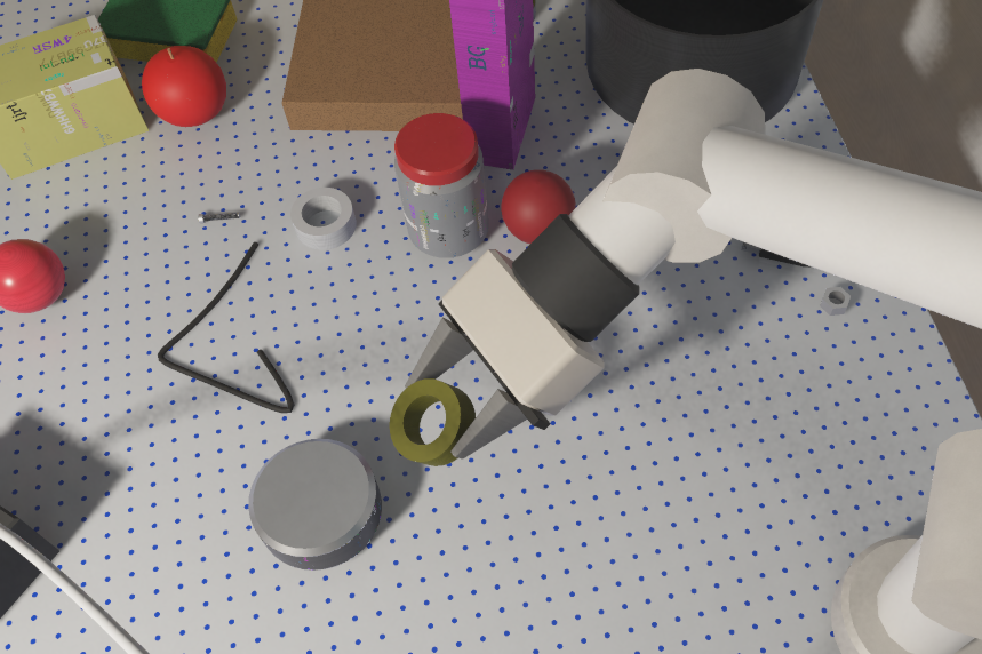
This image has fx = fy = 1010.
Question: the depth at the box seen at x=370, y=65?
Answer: 87.3 centimeters

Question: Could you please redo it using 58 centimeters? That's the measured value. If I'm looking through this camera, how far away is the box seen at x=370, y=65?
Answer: 58 centimeters

